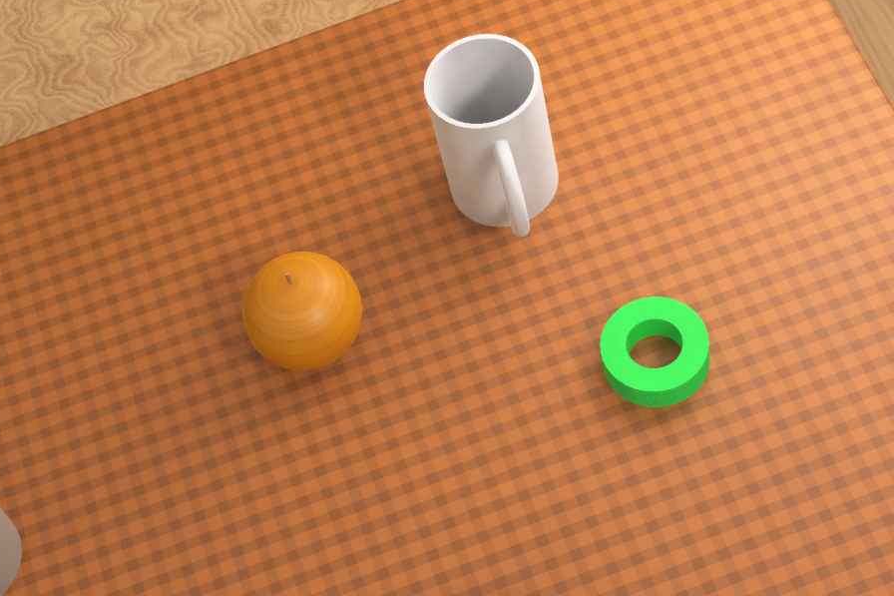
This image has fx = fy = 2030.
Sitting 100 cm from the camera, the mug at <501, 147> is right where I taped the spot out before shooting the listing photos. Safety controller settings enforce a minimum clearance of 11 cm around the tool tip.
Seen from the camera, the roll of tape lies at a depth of 98.5 cm.
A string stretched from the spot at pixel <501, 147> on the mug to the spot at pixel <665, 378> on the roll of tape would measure 13.9 cm.
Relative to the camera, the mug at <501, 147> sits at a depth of 100 cm.
